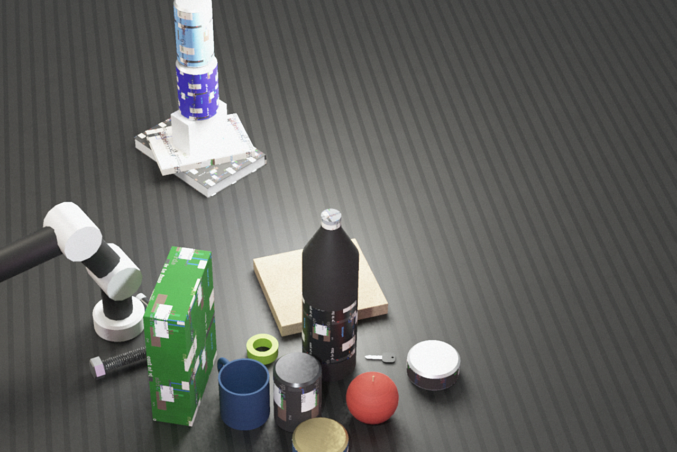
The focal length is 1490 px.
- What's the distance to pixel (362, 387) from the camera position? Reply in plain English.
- Depth: 7.5 ft.
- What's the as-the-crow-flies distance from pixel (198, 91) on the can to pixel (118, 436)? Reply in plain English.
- I'd say 2.3 ft.
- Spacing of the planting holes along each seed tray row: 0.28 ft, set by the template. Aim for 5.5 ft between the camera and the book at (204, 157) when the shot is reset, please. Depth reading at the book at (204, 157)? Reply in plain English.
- 9.1 ft from the camera.
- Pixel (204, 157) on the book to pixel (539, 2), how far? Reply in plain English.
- Somewhere around 3 ft.
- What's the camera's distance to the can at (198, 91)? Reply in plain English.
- Its depth is about 8.8 ft.
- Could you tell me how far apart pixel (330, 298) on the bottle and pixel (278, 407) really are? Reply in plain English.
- ~0.6 ft
